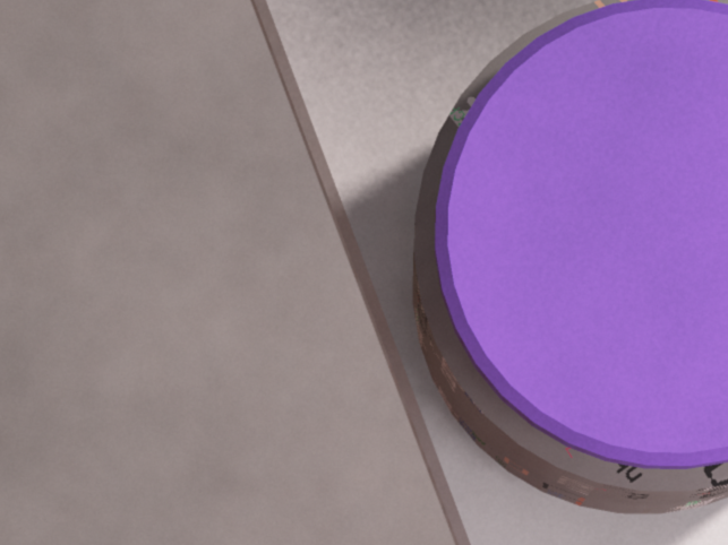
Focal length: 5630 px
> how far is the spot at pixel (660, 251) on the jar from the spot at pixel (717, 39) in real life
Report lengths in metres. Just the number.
0.035
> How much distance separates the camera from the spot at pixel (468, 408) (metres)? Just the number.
0.947
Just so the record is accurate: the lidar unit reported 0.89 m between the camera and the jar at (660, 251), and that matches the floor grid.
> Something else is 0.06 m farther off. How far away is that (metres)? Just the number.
0.95
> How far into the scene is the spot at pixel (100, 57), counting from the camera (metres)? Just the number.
1.826
